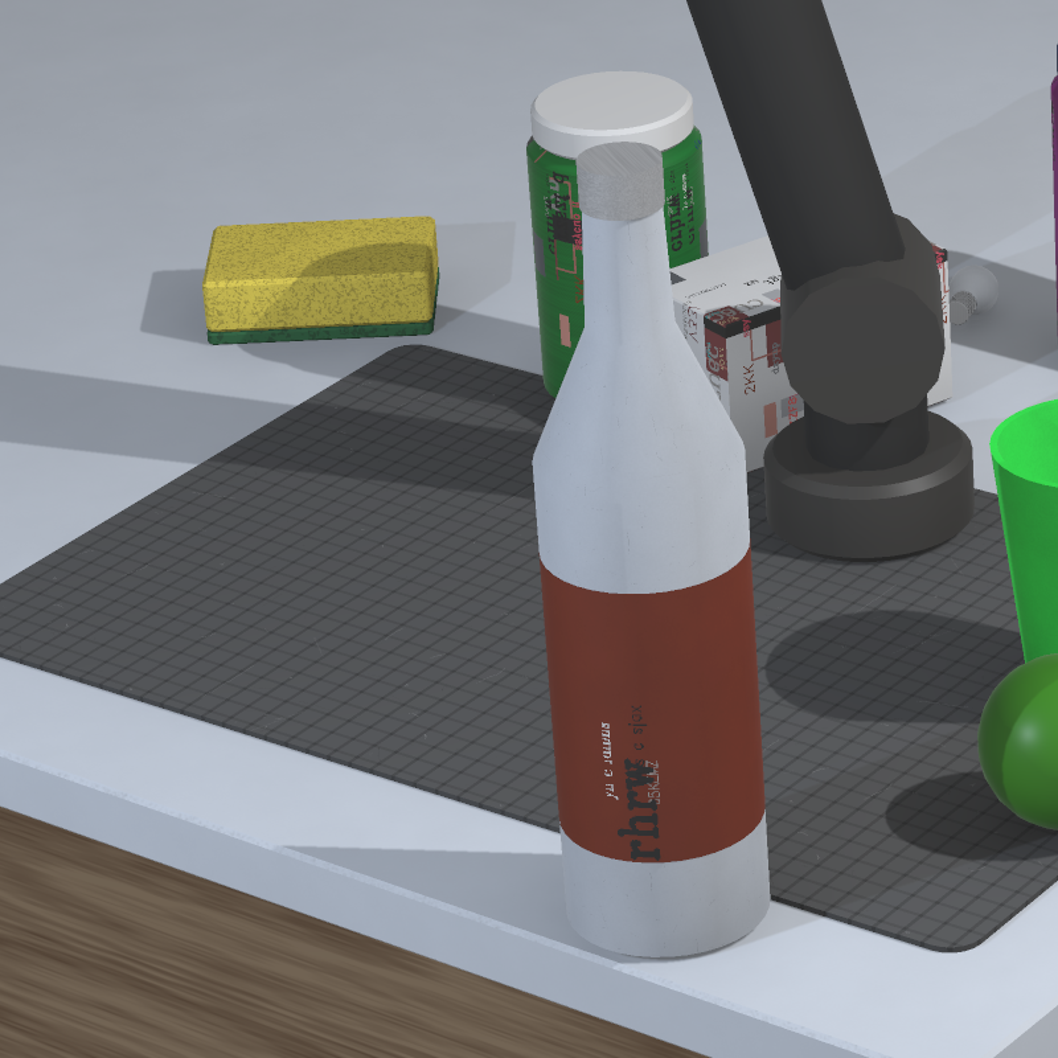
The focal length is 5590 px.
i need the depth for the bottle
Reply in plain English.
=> Estimated at 1.98 metres.
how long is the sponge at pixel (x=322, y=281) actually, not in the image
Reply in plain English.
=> 0.11 metres.
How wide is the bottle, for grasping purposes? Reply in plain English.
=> Approximately 0.07 metres.
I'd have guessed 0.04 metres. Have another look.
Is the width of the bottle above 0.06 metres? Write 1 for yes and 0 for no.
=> 1
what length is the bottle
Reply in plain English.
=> Roughly 0.31 metres.
